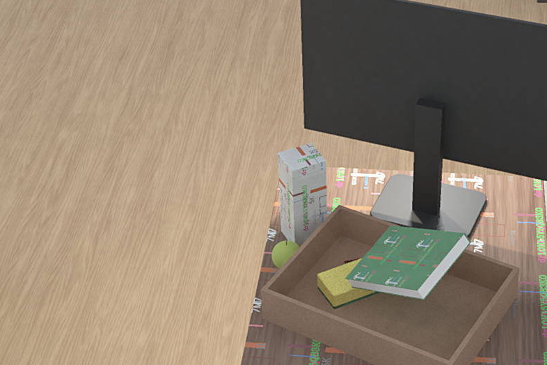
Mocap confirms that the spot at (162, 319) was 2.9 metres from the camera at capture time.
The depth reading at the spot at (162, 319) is 2.9 metres.
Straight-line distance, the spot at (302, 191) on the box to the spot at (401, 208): 0.21 metres.
